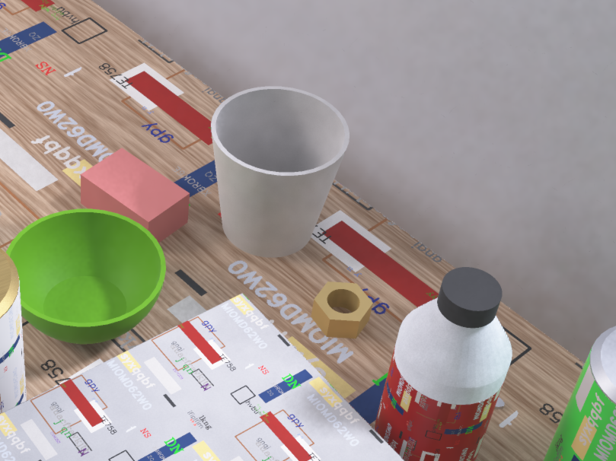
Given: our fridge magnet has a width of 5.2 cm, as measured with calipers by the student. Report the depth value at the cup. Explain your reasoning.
True size ≈ 8.0 cm
Edge pixels: (213, 146), (328, 192)
Size in the image = √((328 - 213)² + (192 - 146)²) = 124 px
Focal length ≈ 1250 px
Depth = focal length · true size / size in the image = 1250 · 8.0 / 124 = 80.6 cm
